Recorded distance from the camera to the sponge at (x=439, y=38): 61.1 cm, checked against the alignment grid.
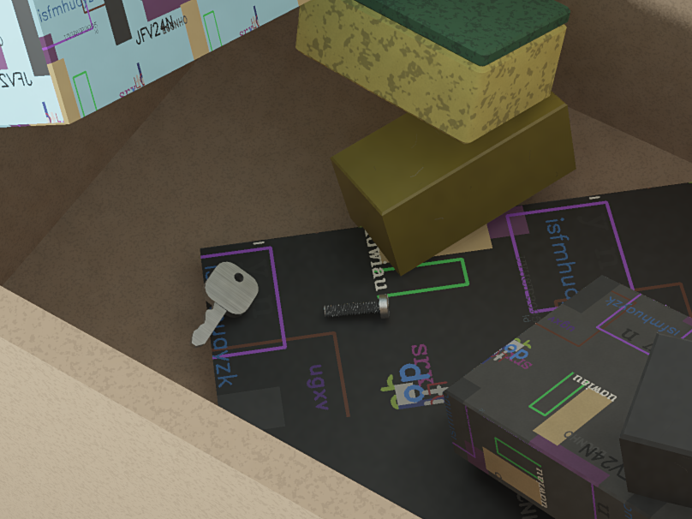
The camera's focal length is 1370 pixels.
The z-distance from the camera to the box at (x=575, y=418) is 56.5 cm.
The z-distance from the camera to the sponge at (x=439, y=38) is 61.1 cm.
